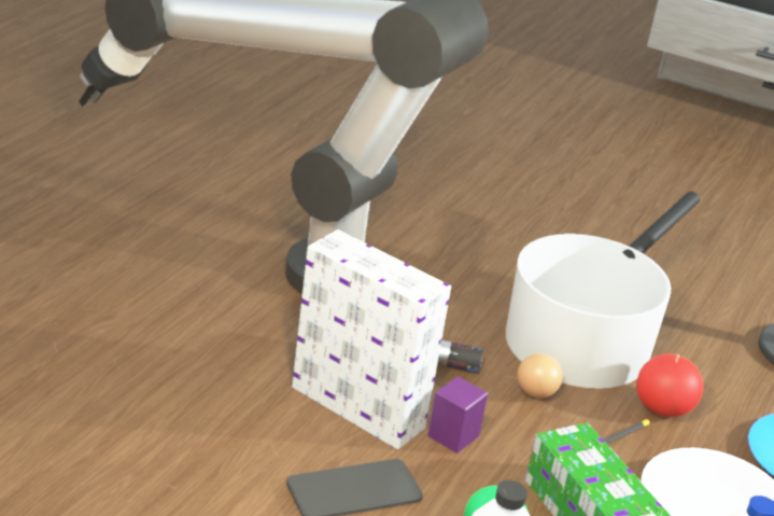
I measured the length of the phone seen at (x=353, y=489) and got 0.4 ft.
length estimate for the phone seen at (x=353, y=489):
0.4 ft.
